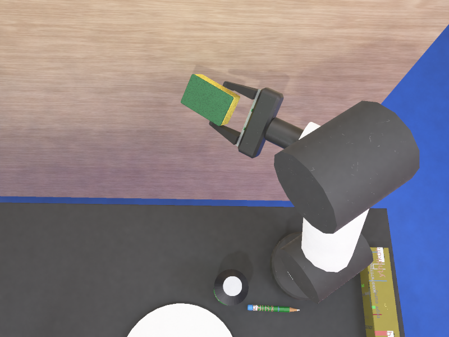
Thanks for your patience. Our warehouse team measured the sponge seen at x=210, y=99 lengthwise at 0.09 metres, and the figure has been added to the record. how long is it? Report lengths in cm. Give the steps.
Real span ≈ 9.0 cm (from the question)
So the length is 9.0 cm.
